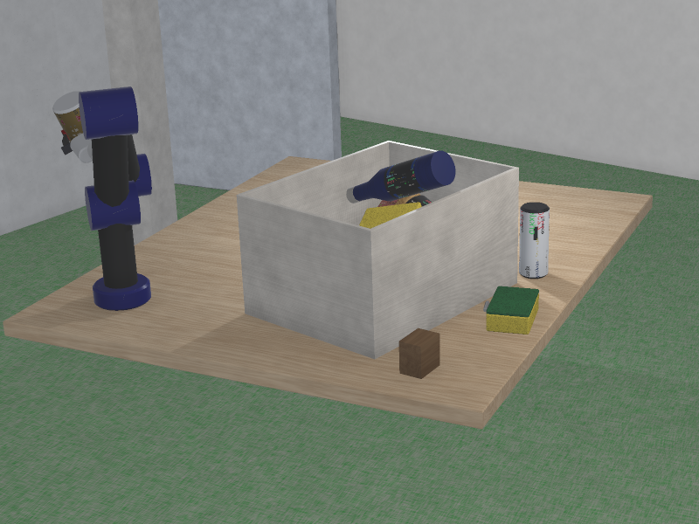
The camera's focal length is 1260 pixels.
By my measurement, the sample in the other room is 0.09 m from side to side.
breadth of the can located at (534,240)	0.05 m
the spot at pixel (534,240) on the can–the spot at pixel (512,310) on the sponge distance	0.23 m
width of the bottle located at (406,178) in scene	0.06 m
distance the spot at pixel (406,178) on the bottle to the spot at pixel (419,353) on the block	0.36 m
